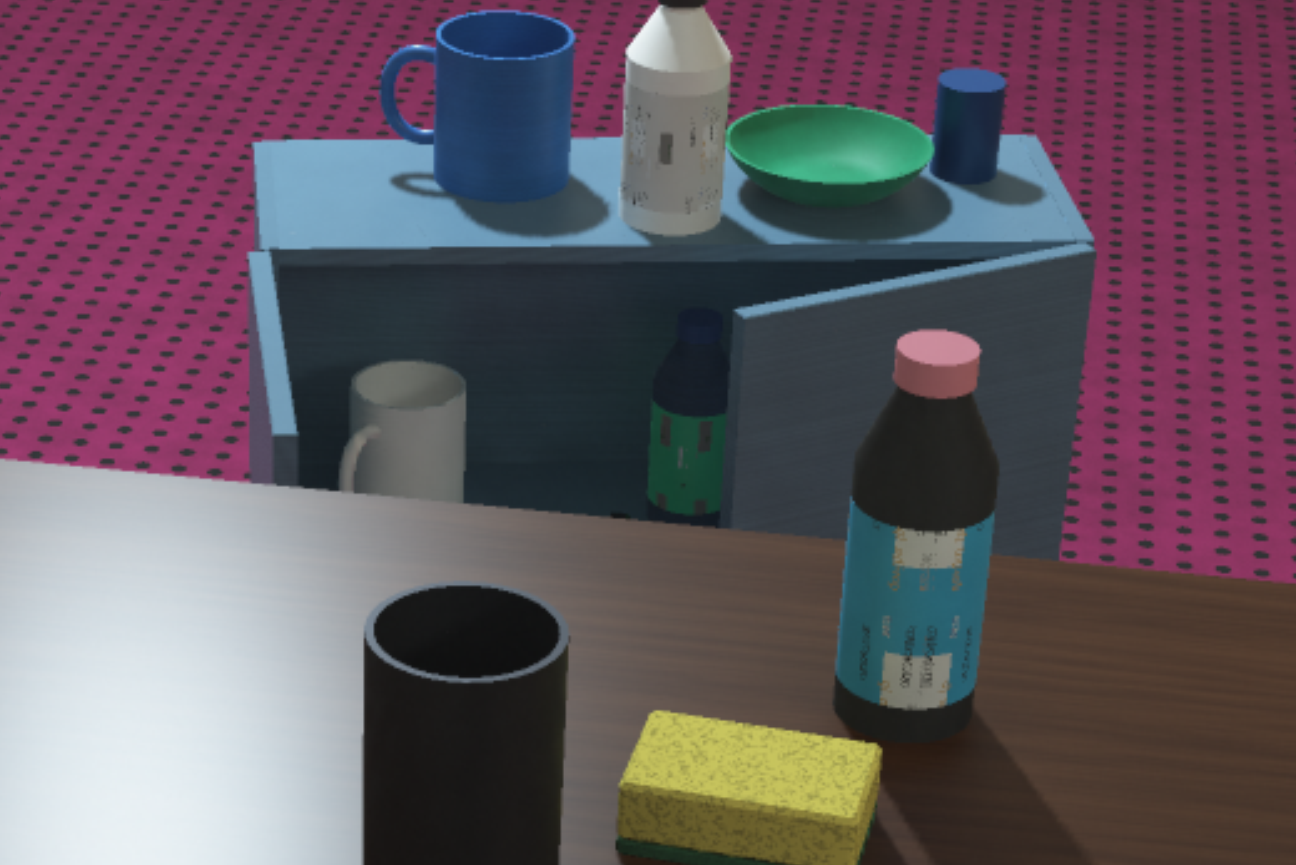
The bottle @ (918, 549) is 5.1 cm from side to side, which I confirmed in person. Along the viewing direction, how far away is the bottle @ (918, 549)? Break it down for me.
True span ~ 5.1 cm (from the question)
Opposite edges: (847, 529), (991, 542)
Span in pixels = sqrt((991 - 847)**2 + (542 - 529)**2) = 145 px
Focal length ~ 3600 px
Distance from the camera = focal length * true span / span in pixels = 3600 * 5.1 / 145 = 126.6 cm
